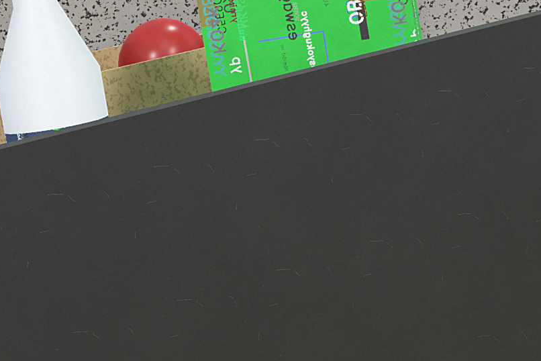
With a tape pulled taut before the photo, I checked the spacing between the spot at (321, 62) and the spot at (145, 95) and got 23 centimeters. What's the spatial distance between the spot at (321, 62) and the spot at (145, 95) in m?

0.23 m

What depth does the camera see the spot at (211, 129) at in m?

Around 2 m

